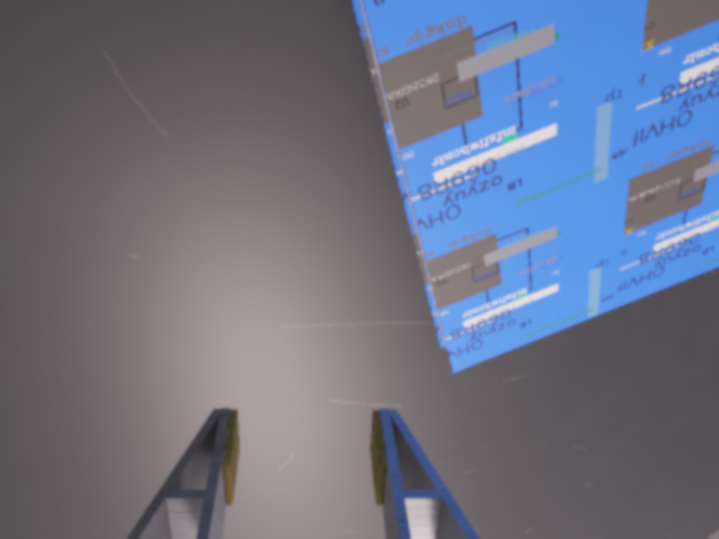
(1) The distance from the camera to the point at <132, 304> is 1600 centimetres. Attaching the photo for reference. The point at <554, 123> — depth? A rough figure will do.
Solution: 17 centimetres
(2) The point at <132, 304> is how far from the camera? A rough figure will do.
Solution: It looks closer to 19 centimetres, so I'd double-check that 1600 centimetres.
